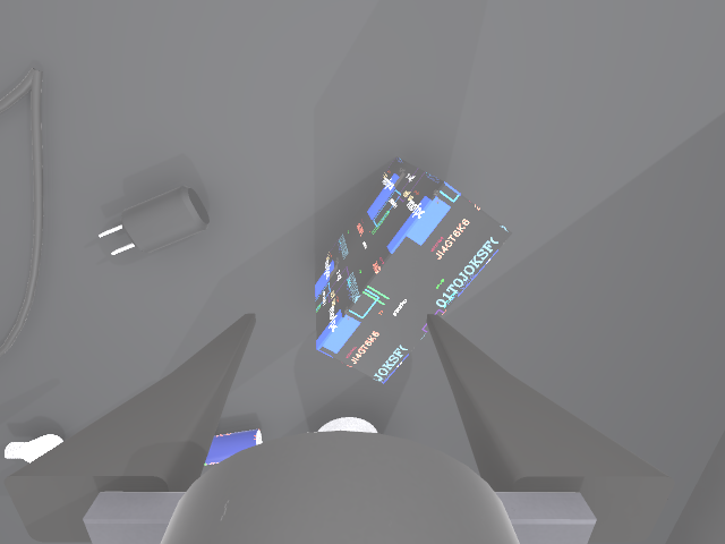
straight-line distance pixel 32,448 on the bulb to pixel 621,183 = 18.5 inches
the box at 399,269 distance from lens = 6.6 inches
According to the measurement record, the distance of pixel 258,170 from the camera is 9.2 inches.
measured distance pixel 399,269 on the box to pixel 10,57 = 9.4 inches
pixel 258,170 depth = 9.2 inches
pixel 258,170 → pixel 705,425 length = 18.5 inches
